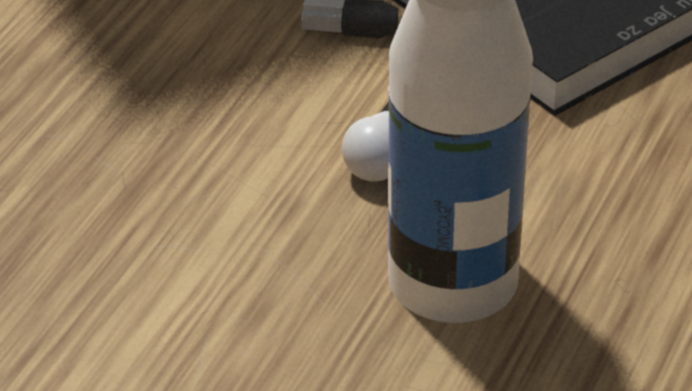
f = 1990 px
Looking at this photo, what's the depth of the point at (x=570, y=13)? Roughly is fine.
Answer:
73 cm from the camera.
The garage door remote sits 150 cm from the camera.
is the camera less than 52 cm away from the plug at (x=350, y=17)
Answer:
no
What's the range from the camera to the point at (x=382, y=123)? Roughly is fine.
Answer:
About 67 cm from the camera.
